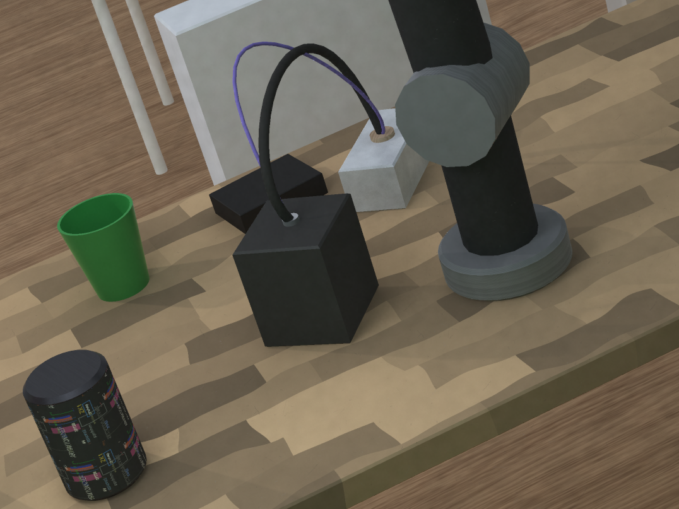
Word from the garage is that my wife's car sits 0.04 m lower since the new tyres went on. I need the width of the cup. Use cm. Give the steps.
Depth: about 162.3 cm
Edges: (80, 265), (138, 230)
Apparent size = sqrt((138 - 80)^2 + (265 - 230)^2) = 68 px
Focal length: about 1610 px
True size = depth * apparent size / focal length = 162.3 * 68 / 1610 = 6.9 cm
